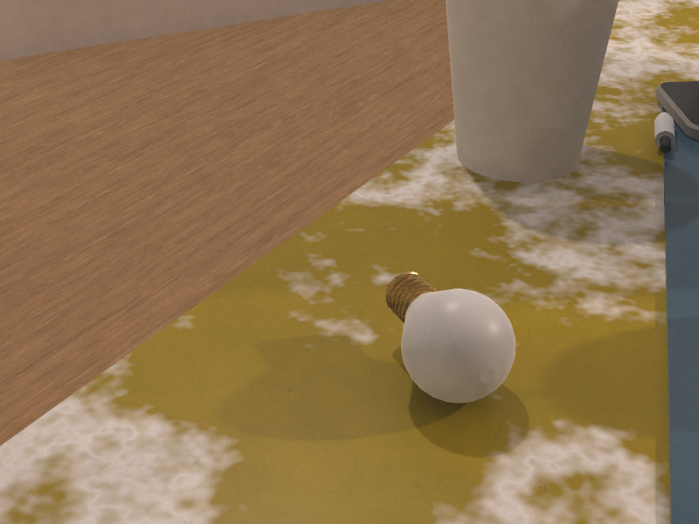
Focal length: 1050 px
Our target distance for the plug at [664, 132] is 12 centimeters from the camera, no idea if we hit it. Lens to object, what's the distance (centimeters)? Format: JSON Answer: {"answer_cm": 52.8}
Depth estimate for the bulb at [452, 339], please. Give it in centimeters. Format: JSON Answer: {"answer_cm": 33.3}
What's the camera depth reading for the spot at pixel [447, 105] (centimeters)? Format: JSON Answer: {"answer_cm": 291.5}
